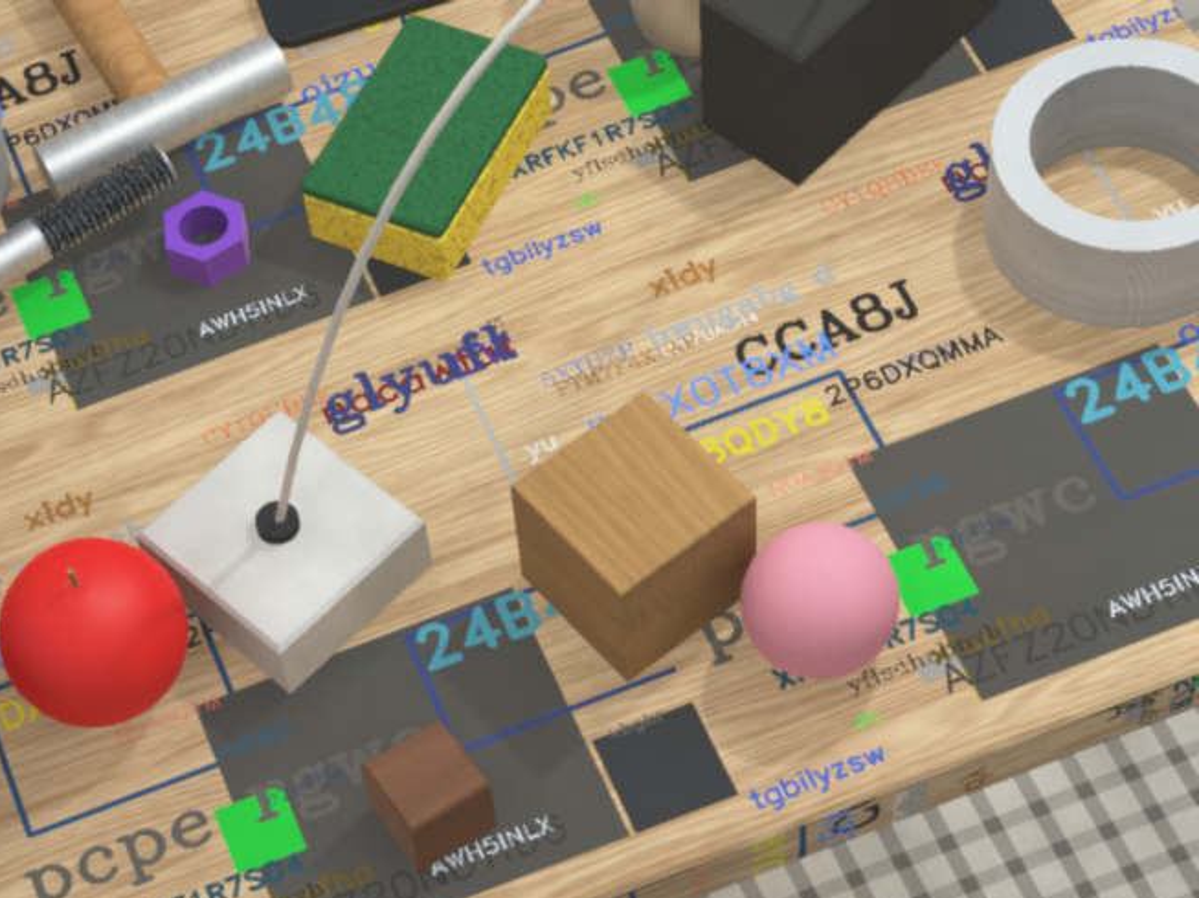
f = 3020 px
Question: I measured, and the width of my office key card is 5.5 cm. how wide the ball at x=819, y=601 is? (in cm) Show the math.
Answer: Depth ≈ 107.4 cm
Edges: (740, 600), (898, 600)
Size in the image = 898 - 740 = 158 px
Physical size = depth * size in the image / focal length = 107.4 * 158 / 3020 = 5.6 cm
